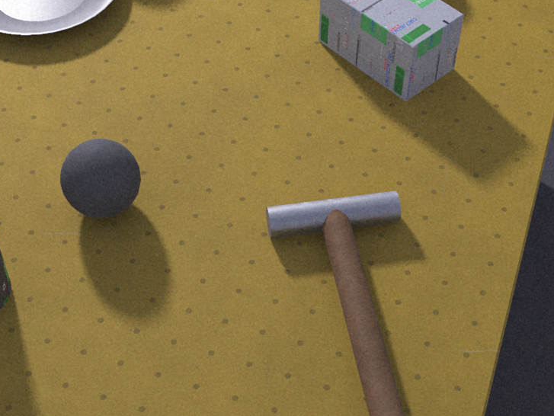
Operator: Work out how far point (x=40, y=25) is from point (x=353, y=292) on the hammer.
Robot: 18 in
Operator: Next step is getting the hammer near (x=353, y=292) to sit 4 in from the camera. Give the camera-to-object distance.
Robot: 32 in
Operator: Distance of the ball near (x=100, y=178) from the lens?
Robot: 33 in
